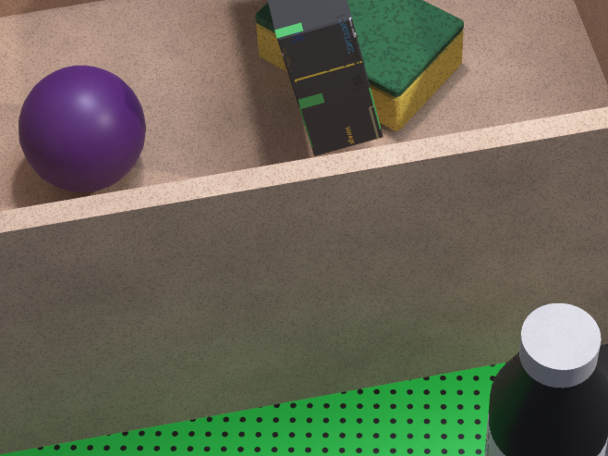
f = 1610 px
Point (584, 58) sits 90.5 centimeters from the camera.
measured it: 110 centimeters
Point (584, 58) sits 110 centimeters from the camera.
